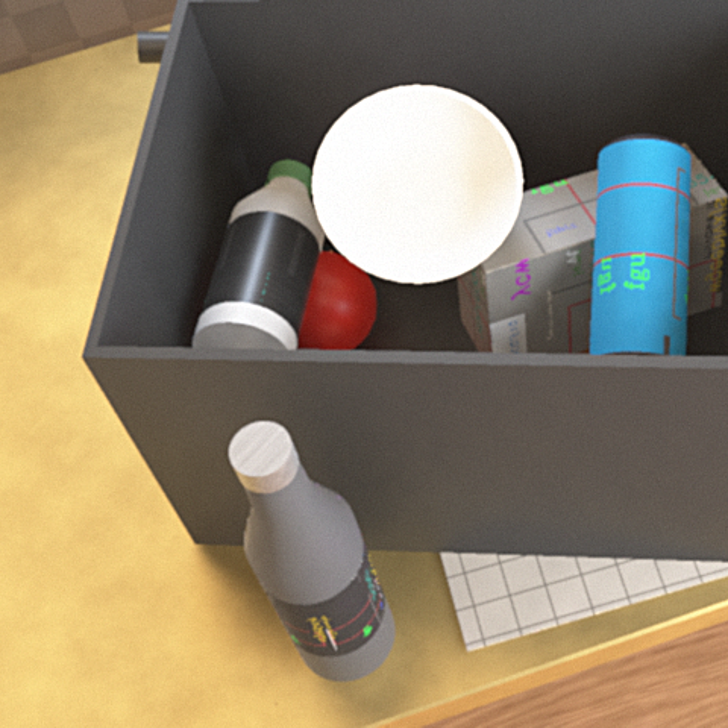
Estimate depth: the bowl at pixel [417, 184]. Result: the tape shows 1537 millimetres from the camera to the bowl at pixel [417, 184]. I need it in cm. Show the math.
Depth = 153.7 cm (given)
So the depth is 153.7 cm.
